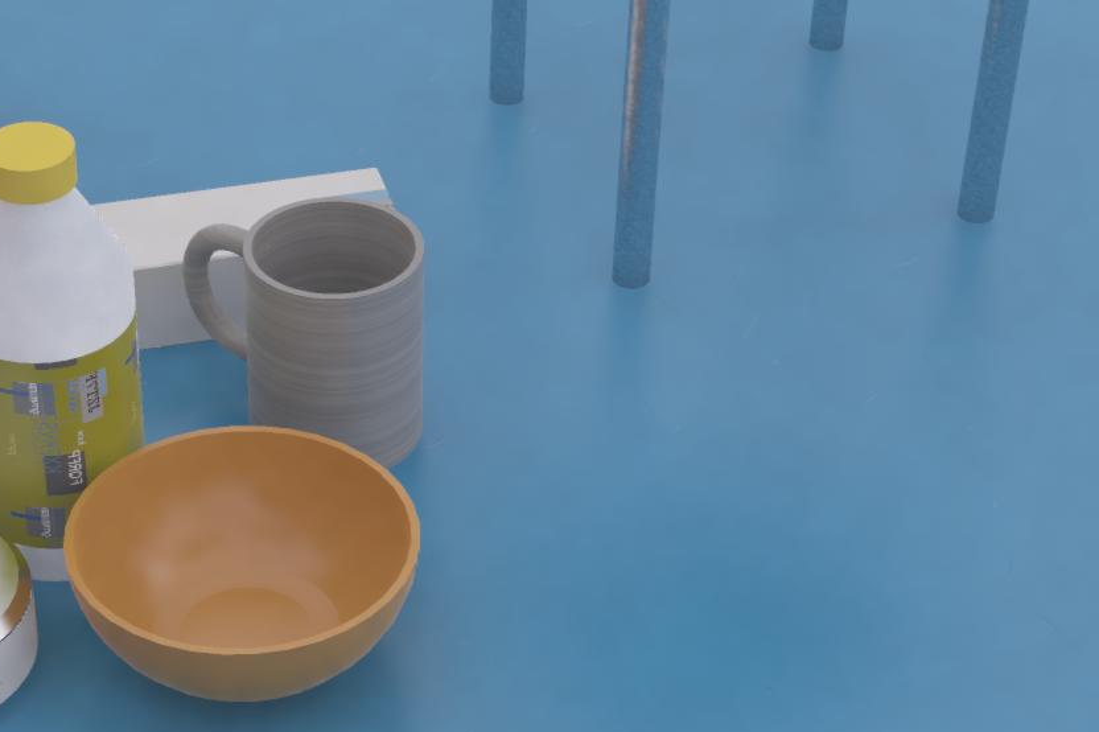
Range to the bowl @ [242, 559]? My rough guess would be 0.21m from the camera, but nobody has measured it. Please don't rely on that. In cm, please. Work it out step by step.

Physical size ≈ 11.6 cm
Opposite edges: (66, 563), (416, 563)
Apparent size = 416 - 66 = 350 px
Focal length ≈ 2820 px
Depth = focal length * physical size / apparent size = 2820 * 11.6 / 350 = 93.5 cm
